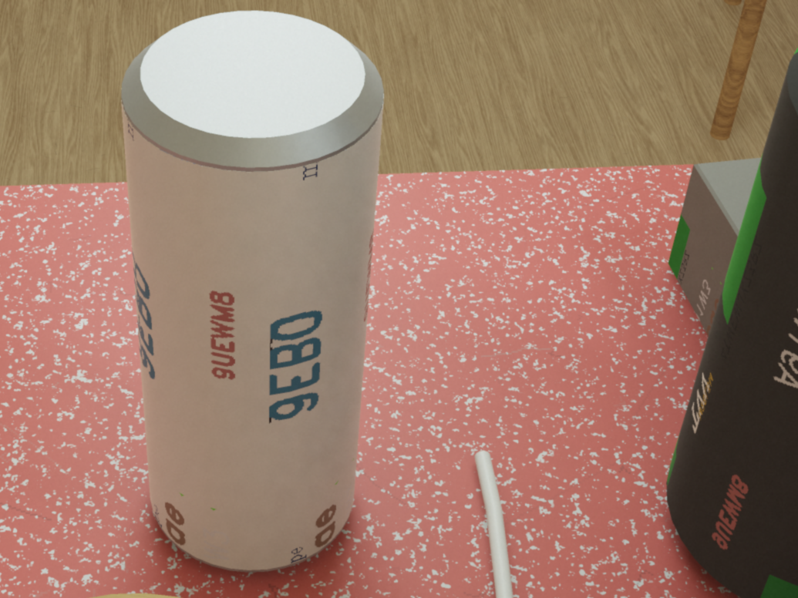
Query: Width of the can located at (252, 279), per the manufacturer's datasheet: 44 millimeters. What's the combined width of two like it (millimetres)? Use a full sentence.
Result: It works out to 88 millimeters.
